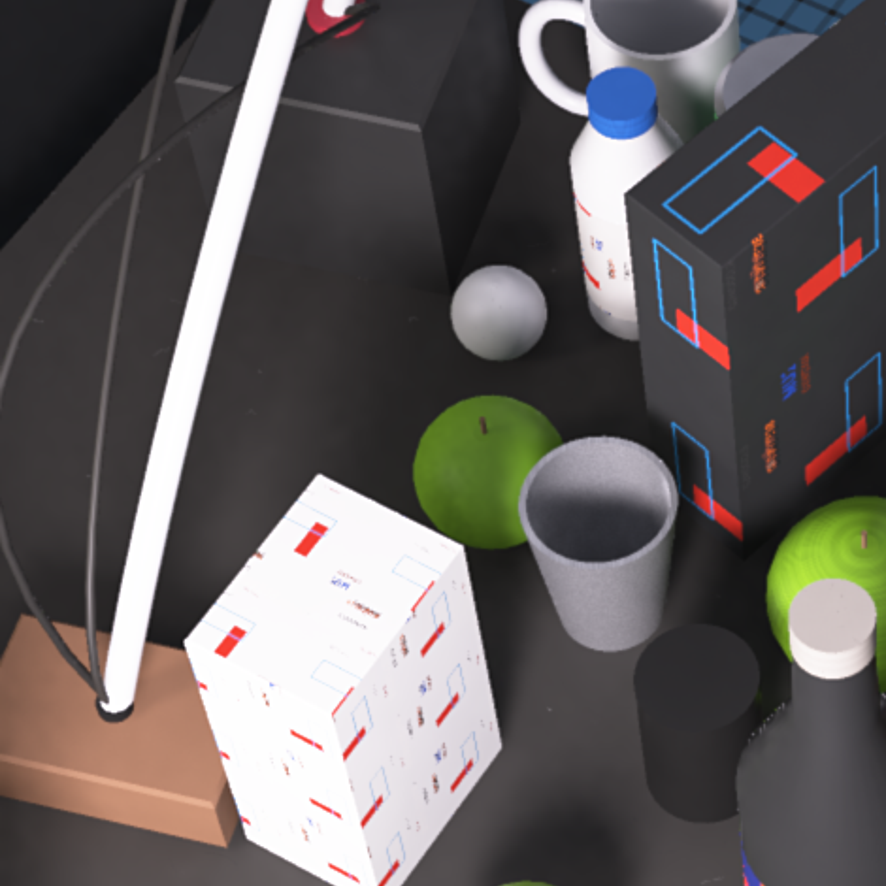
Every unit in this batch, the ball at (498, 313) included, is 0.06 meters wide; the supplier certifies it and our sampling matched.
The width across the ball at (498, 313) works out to 0.06 meters.
